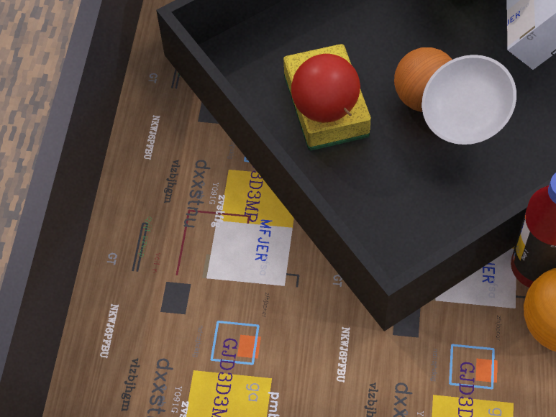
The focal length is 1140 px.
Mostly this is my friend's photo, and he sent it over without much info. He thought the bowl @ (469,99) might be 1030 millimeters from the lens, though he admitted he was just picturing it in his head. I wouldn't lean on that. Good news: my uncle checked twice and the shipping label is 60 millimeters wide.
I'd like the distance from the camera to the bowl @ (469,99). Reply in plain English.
The depth is 1128 millimeters.
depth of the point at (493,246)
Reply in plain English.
Roughly 1071 millimeters.
